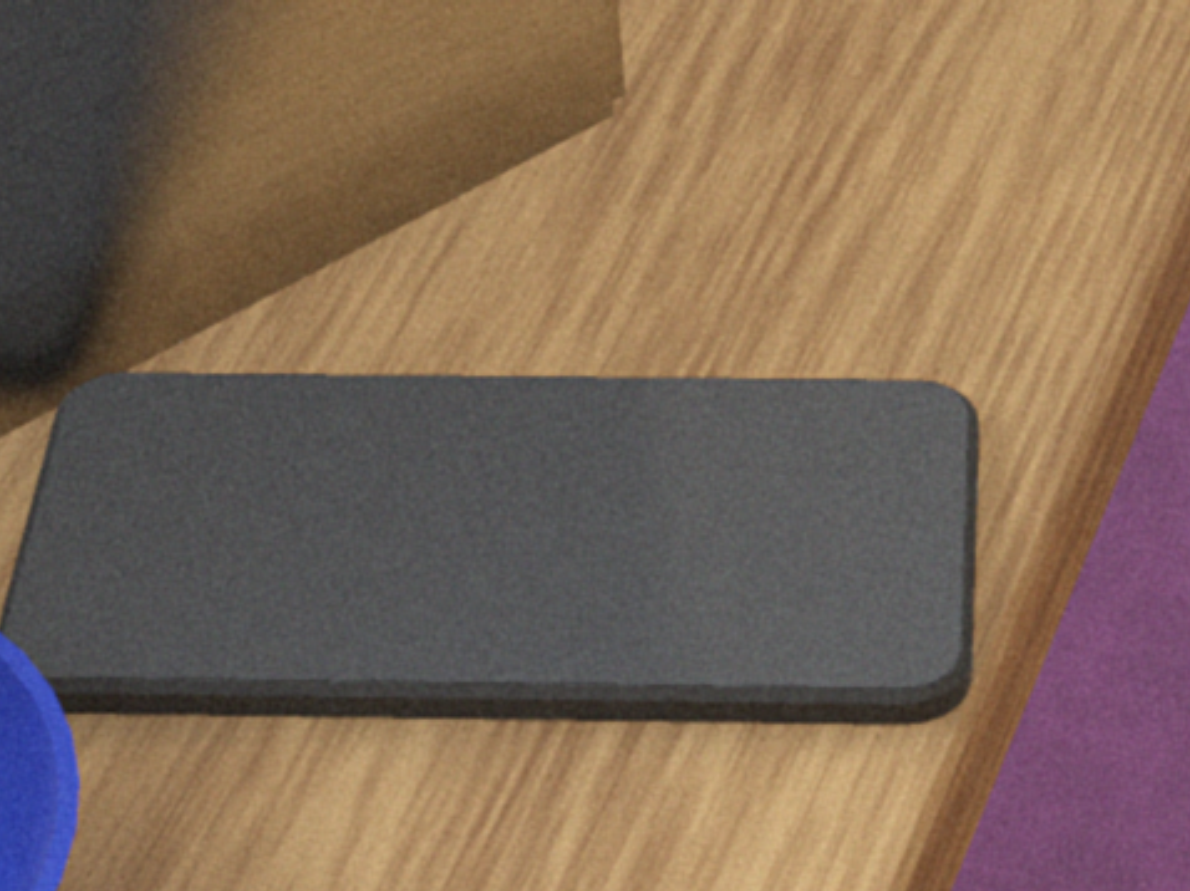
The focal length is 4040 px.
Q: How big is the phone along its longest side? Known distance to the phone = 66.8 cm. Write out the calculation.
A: Distance from the camera ≈ 66.8 cm, as given
Edges: (22, 540), (975, 553)
Size in the image = √((975 - 22)² + (553 - 540)²) = 953 px
Actual size = distance from the camera · size in the image / focal length = 66.8 · 953 / 4040 = 15.8 cm
